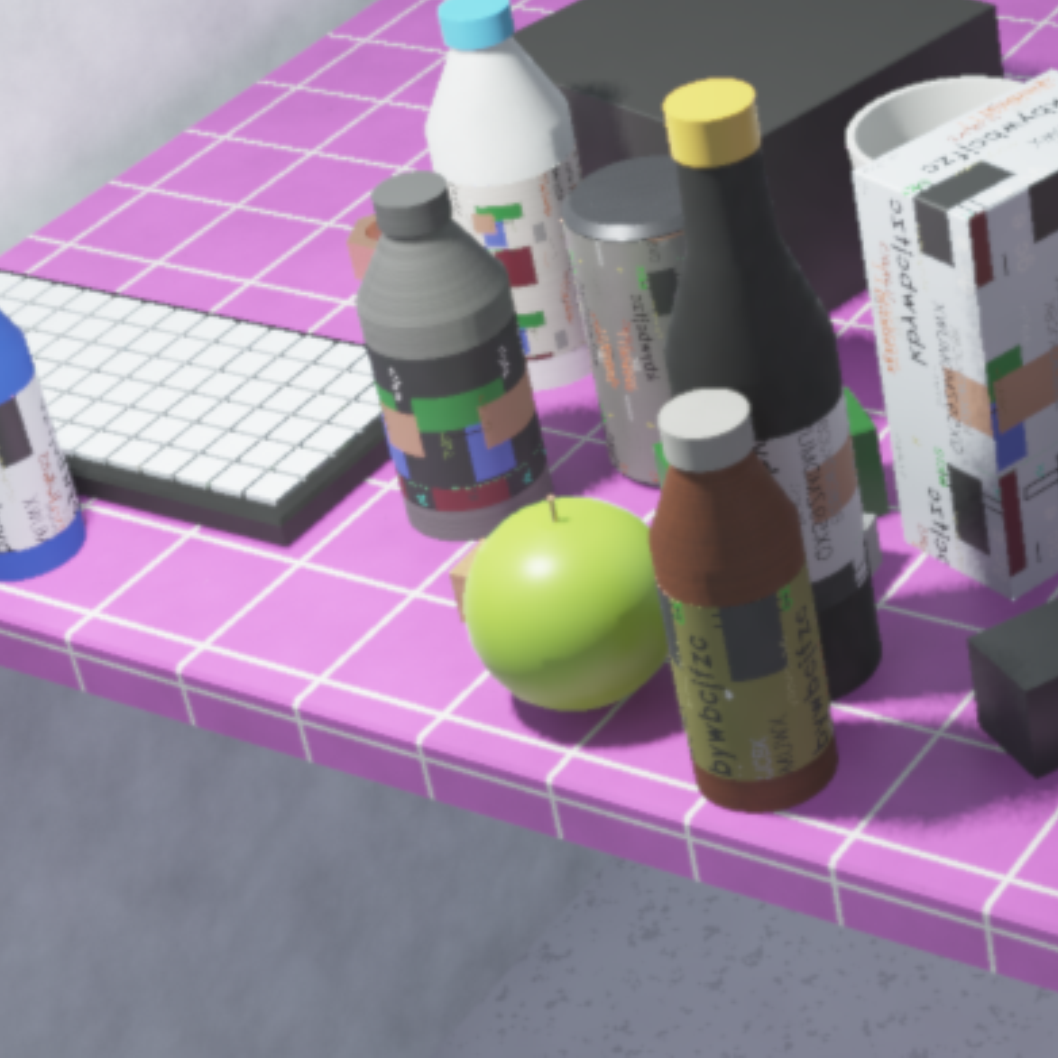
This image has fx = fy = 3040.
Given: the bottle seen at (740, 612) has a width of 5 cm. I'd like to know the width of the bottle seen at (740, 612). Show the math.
Physical size: about 5.0 cm (from the question)
No estimate is needed, so the answer is 5.0 cm.
